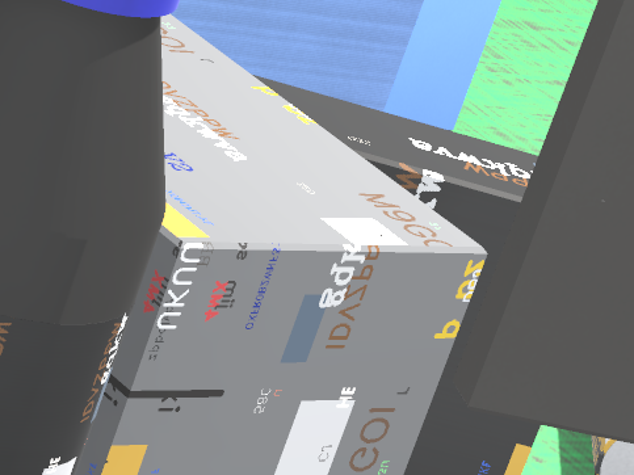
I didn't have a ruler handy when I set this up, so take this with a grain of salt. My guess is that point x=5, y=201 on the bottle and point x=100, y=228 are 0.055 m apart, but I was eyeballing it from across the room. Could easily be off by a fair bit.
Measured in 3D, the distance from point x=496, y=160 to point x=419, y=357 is 0.083 m.
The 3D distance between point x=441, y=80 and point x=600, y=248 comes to 0.414 m.
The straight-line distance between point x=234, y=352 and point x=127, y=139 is 0.064 m.
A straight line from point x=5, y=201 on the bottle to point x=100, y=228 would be 0.015 m long.
